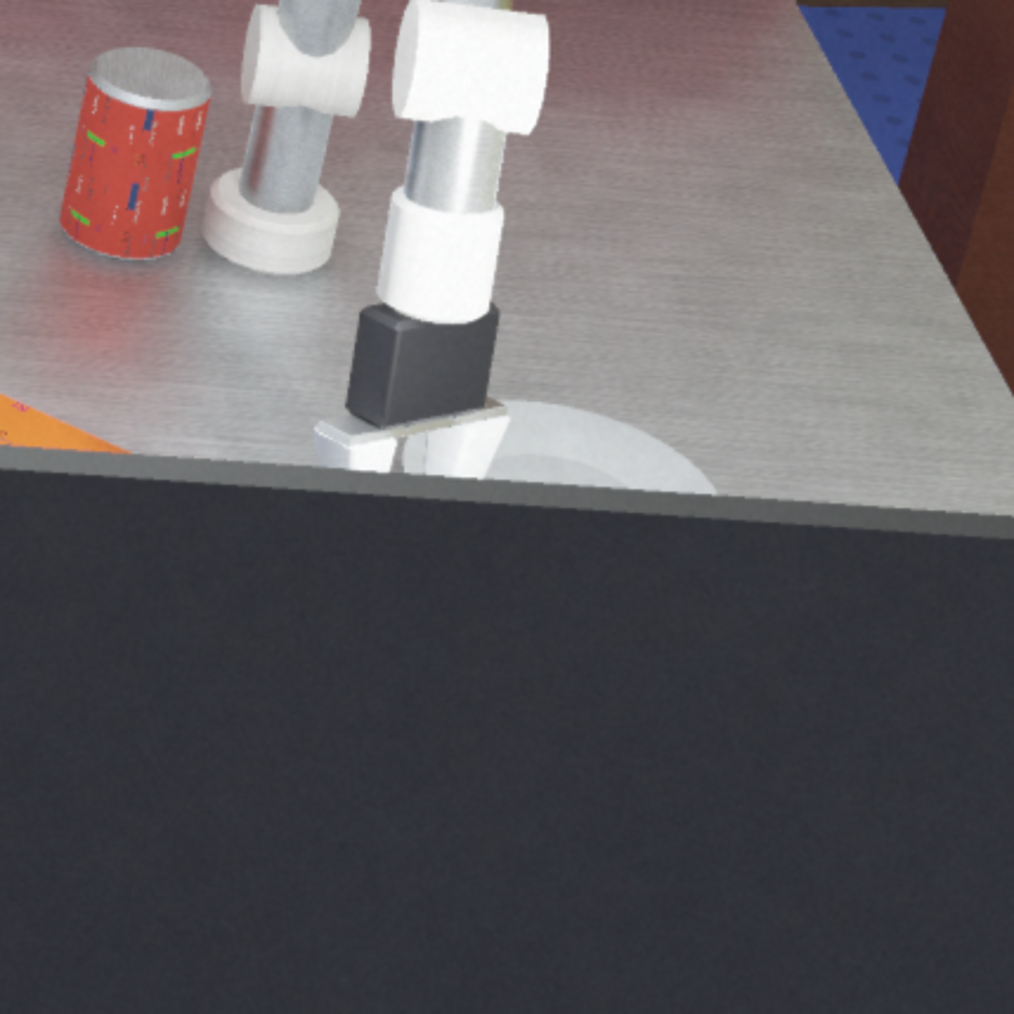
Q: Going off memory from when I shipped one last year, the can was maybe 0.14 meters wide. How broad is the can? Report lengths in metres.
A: 0.07
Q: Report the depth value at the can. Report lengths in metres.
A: 3.34
